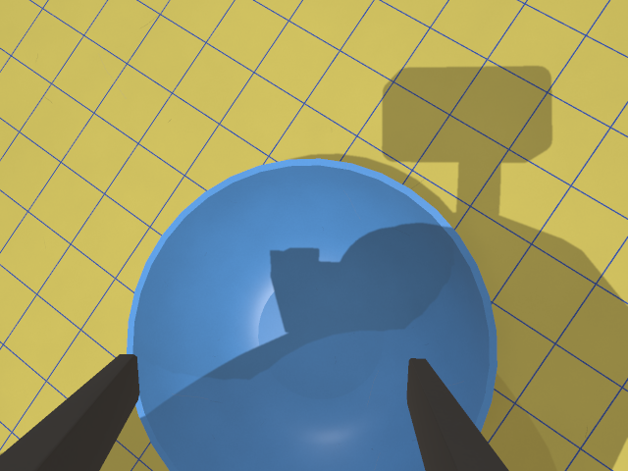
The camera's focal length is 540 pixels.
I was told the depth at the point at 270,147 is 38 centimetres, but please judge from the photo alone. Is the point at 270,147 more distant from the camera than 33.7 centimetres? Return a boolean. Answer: False
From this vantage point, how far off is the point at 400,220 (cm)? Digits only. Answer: 24.3
